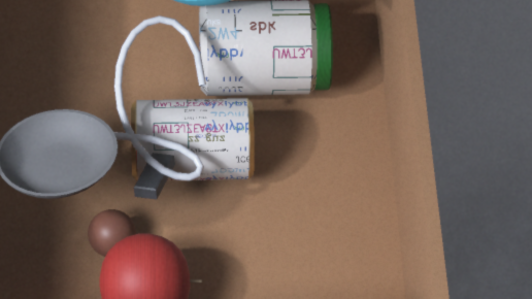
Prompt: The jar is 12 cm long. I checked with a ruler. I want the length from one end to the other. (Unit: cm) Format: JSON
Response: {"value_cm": 12}

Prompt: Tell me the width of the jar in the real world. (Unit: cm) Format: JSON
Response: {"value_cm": 9}

